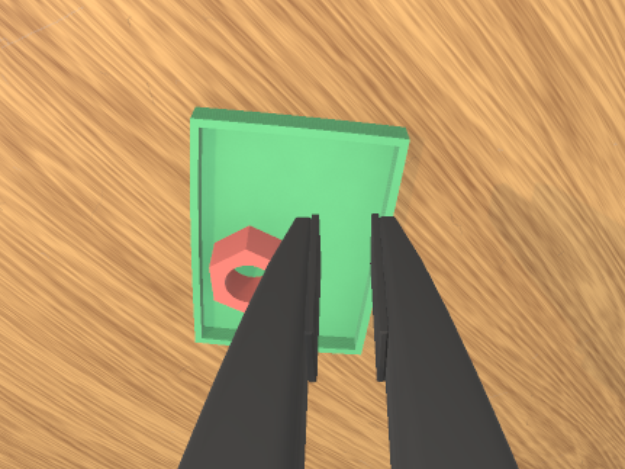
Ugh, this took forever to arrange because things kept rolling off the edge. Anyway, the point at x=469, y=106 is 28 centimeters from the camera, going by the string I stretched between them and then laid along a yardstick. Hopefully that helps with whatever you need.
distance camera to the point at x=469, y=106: 28 centimeters.
